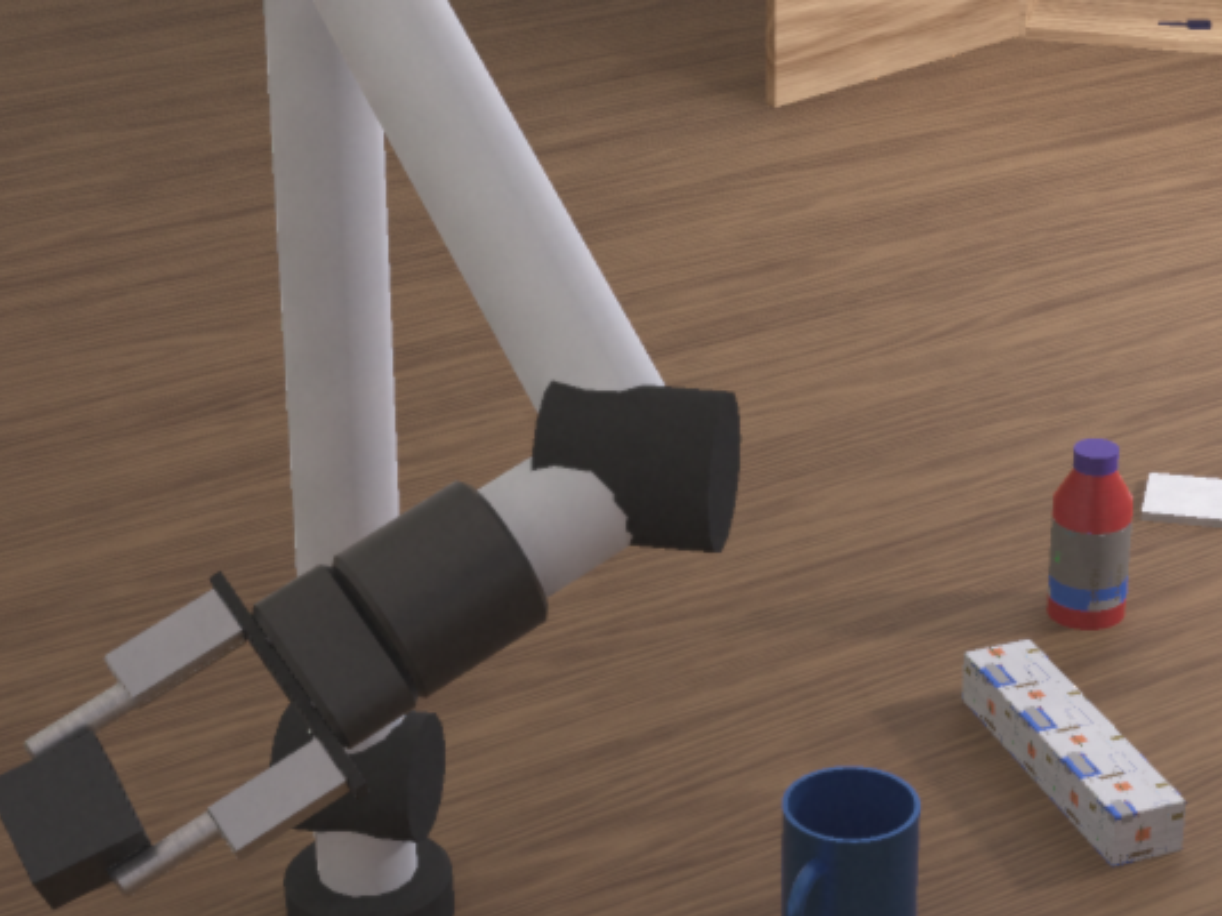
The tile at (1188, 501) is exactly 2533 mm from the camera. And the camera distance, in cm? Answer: 253.3 centimeters
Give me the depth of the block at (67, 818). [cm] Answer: about 141.6 centimeters
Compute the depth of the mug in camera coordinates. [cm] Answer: about 187.6 centimeters
